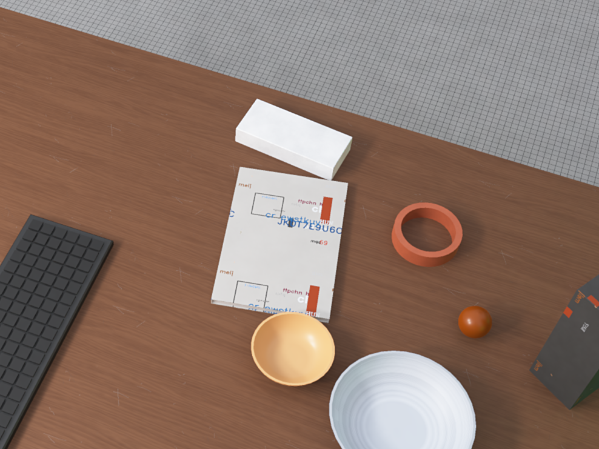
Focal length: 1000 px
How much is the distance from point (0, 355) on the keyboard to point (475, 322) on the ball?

2ft

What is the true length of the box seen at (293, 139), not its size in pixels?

0.5ft

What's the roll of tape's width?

0.3ft

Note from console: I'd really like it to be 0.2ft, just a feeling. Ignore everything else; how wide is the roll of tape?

0.3ft

